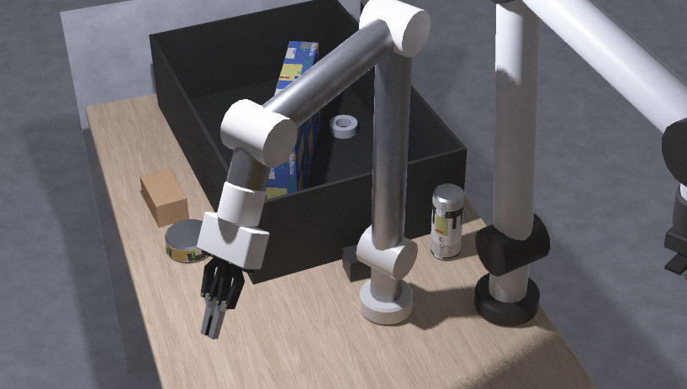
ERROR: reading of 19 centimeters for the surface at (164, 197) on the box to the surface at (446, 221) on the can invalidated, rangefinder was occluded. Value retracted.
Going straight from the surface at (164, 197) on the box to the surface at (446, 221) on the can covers 52 centimeters.
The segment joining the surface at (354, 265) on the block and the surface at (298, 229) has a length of 11 centimeters.
